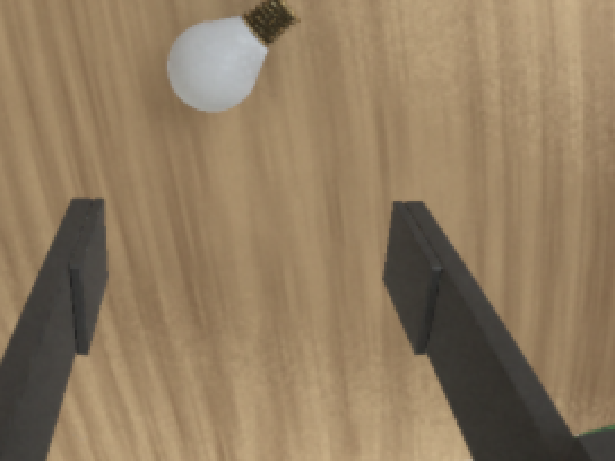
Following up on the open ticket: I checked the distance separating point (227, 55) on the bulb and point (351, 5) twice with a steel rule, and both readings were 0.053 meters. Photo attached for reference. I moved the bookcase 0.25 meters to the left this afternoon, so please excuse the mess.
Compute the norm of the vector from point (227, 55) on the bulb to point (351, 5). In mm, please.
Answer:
53
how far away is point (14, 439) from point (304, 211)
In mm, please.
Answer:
179
